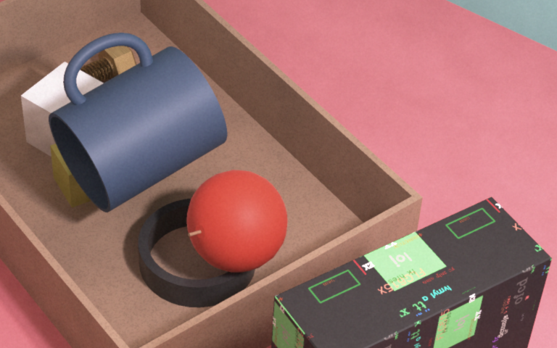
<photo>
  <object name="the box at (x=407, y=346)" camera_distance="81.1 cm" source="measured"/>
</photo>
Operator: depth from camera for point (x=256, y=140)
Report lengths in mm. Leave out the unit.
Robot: 1199
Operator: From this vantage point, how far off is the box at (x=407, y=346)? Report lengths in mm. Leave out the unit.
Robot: 811
